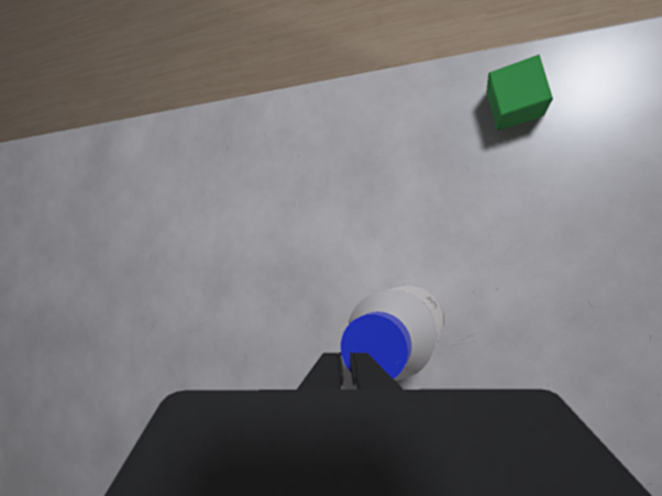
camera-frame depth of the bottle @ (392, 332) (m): 0.168
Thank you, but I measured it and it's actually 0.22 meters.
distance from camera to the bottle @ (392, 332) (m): 0.22
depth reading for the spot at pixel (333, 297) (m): 0.407
